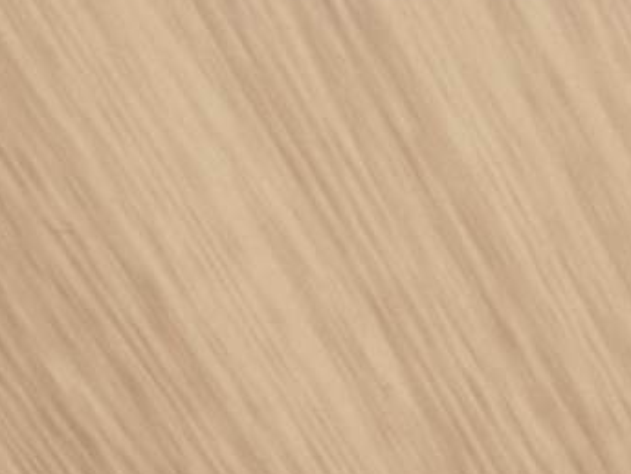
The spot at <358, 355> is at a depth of 20.4 cm.
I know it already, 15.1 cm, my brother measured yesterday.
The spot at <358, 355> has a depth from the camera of 15.1 cm.
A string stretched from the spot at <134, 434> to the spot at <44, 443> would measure 1.4 cm.
